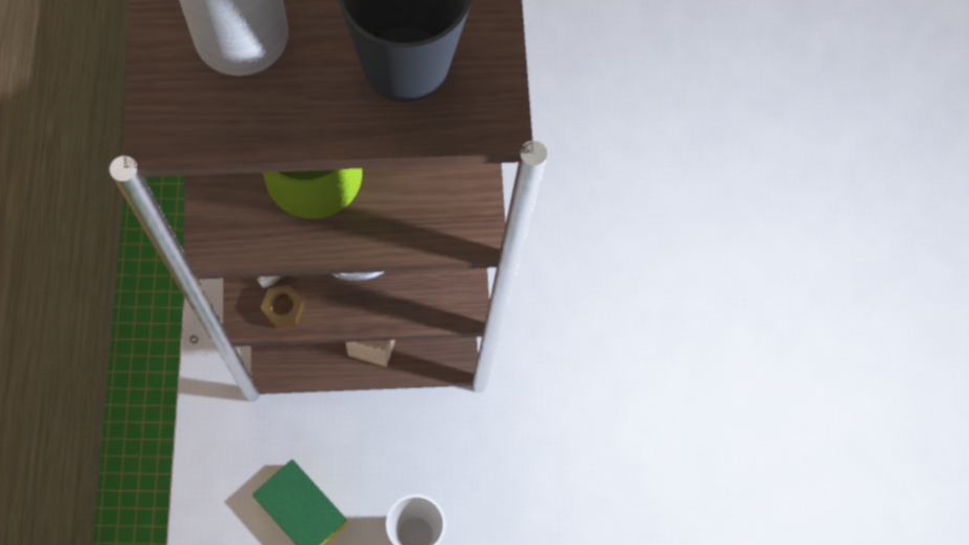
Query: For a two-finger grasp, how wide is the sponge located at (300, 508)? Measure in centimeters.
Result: about 6.2 cm
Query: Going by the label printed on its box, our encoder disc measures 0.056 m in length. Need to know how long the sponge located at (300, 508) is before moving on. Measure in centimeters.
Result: about 10.2 cm
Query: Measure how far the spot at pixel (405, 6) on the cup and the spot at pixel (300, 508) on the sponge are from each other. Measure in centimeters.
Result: about 73.4 cm
